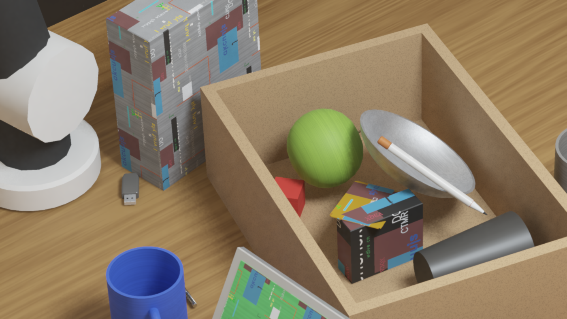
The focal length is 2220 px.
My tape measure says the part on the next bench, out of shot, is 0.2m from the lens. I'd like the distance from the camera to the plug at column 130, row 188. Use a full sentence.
Seen from the camera, the plug at column 130, row 188 lies at a depth of 2.34m.
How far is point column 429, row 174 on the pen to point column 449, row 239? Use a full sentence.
In the real scene, point column 429, row 174 on the pen and point column 449, row 239 are separated by 0.07m, point to point.
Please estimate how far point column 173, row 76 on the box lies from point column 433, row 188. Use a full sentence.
The vector from point column 173, row 76 on the box to point column 433, row 188 has a length of 0.3m.
